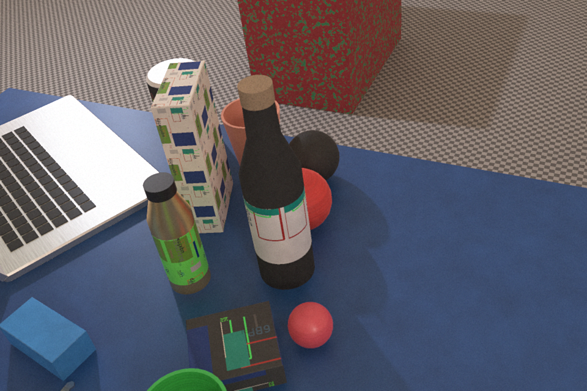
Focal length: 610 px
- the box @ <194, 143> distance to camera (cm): 62.9
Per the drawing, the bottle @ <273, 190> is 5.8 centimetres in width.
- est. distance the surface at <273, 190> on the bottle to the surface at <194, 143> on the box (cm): 12.9
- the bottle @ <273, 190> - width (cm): 5.8
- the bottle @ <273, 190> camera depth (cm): 55
